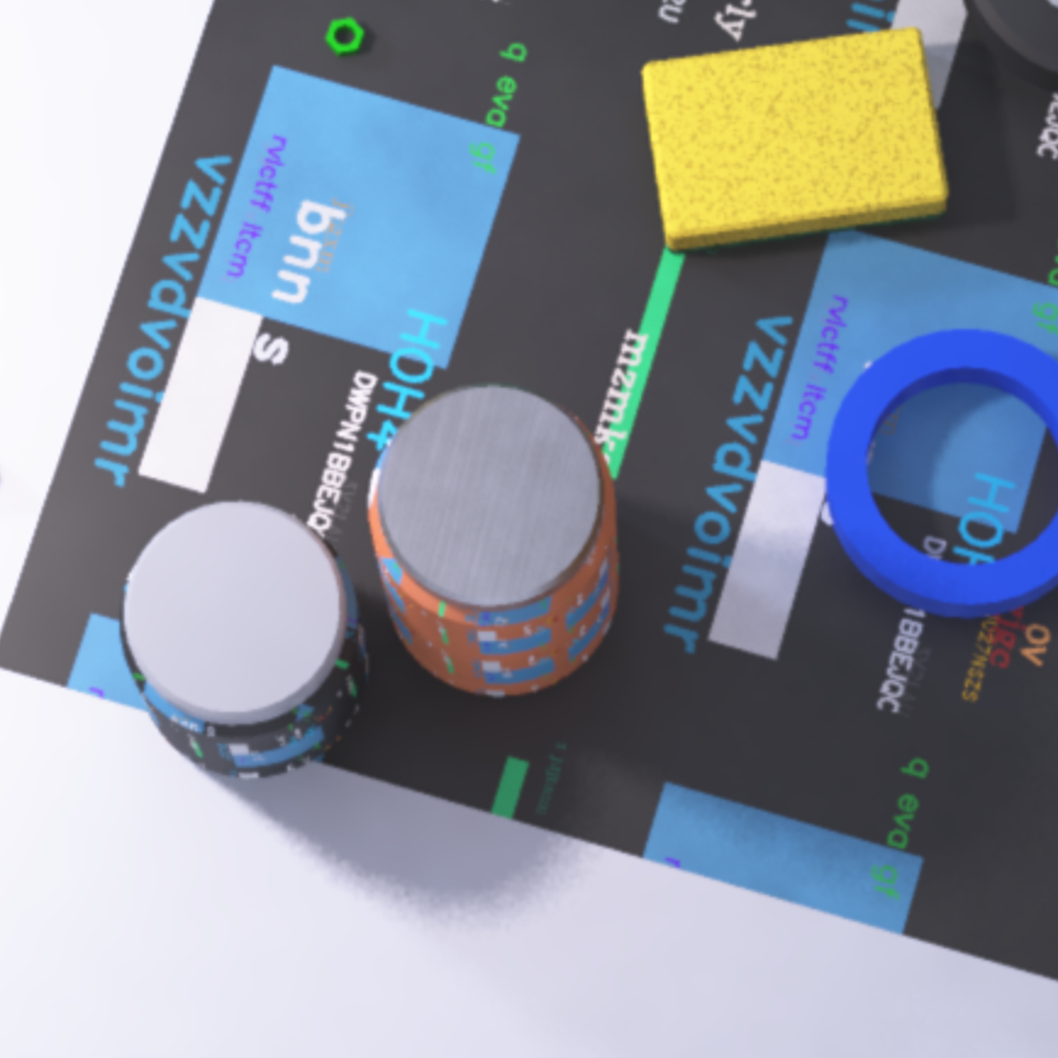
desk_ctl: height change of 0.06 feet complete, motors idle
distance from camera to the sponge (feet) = 7.4
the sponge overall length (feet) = 0.4
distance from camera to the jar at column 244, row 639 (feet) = 6.9
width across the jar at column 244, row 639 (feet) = 0.3
